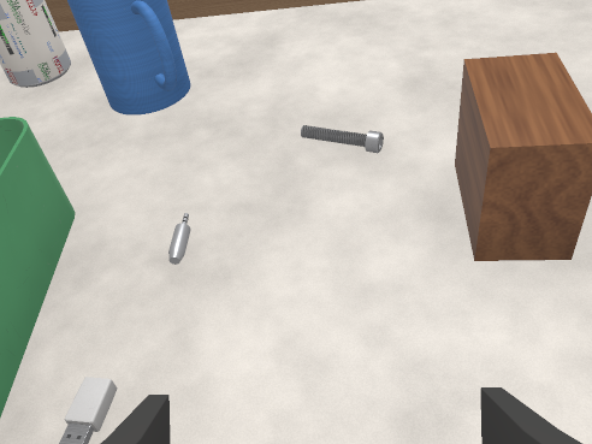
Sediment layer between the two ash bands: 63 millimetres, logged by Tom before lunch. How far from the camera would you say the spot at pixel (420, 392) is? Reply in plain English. Estimated at 256 millimetres.
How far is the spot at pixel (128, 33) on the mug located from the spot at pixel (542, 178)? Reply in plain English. 332 millimetres or so.
